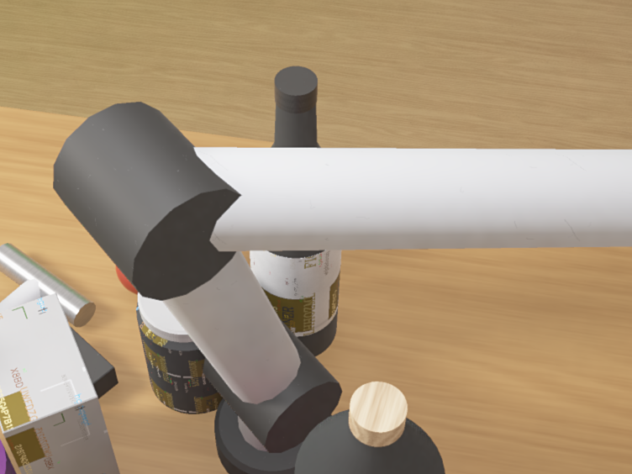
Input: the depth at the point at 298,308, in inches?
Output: 33.6
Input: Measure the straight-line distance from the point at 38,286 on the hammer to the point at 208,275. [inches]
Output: 16.6
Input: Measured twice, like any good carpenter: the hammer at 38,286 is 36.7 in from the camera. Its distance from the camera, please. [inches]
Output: 36.7
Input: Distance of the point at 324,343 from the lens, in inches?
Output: 35.9
